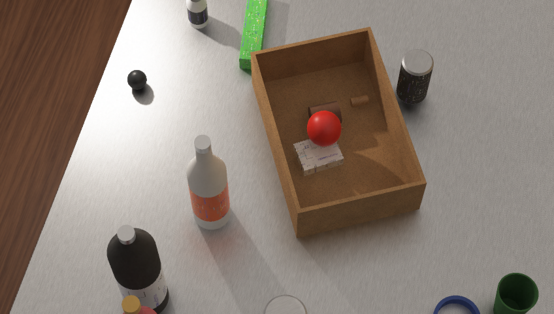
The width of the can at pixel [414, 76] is 0.06 meters.
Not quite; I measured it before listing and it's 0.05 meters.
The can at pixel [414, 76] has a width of 0.05 meters.
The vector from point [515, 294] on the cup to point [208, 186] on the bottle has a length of 0.49 meters.
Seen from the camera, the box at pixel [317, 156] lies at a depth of 1.68 meters.
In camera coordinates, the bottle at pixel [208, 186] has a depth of 1.51 meters.
